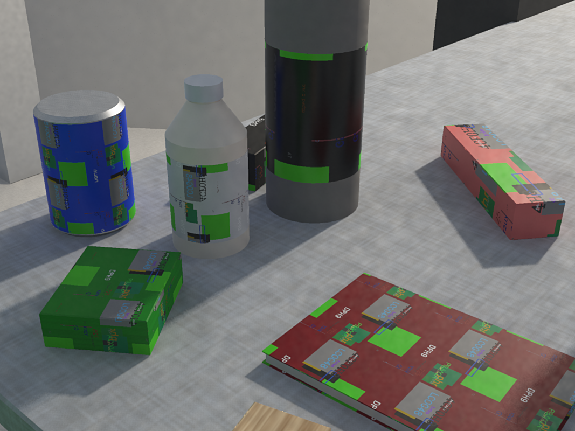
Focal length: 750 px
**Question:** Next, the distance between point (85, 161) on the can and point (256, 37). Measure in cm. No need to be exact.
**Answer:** 225 centimetres.

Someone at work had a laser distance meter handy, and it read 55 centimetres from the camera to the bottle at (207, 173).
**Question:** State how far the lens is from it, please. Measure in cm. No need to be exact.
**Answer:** 55 centimetres.

